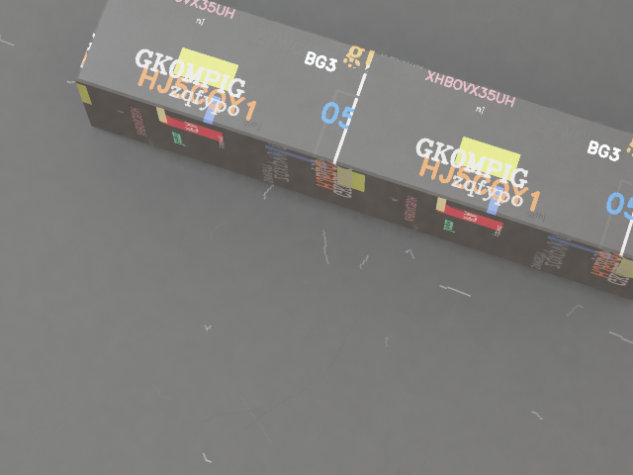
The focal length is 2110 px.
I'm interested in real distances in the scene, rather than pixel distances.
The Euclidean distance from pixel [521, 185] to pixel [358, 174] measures 49 mm.
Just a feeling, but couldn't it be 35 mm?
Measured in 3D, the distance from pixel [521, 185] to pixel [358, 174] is 49 mm.
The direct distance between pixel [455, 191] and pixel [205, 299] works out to 93 mm.
